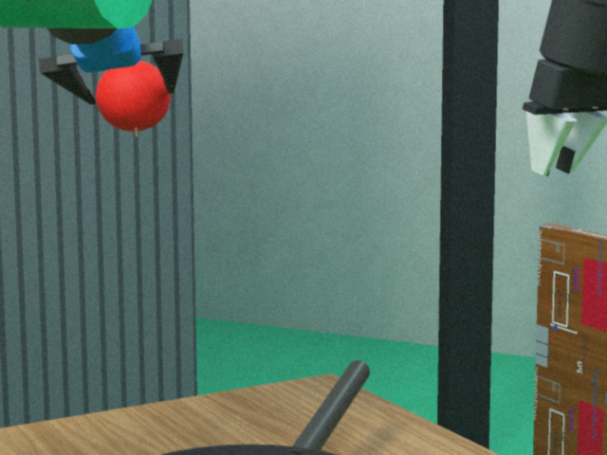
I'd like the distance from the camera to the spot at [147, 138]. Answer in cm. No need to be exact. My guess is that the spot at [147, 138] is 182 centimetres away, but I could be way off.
225 centimetres
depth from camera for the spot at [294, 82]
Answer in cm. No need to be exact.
409 centimetres
